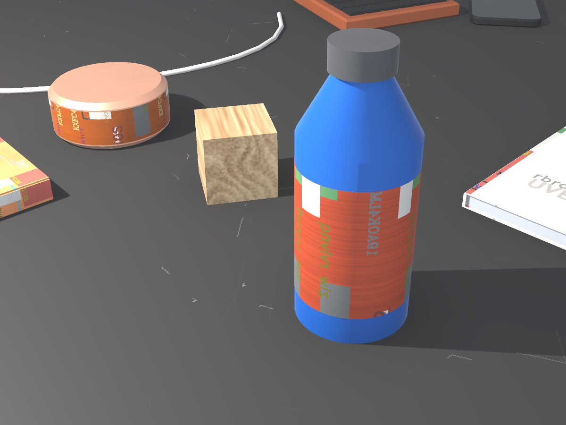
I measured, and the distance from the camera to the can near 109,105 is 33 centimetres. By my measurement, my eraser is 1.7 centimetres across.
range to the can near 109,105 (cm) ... 33
